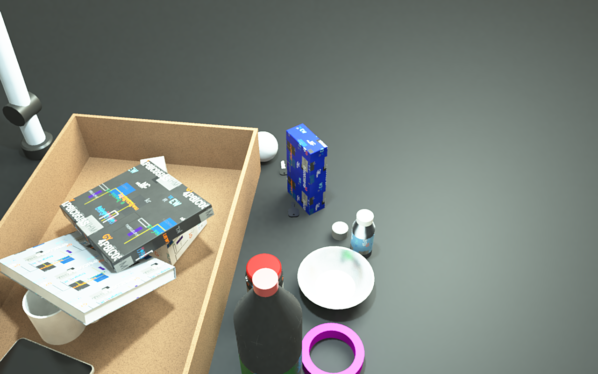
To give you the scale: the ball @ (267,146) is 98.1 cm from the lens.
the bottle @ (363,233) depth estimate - 81.8 cm
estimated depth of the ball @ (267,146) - 98.1 cm
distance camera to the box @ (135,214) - 79.6 cm
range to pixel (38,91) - 117.4 cm
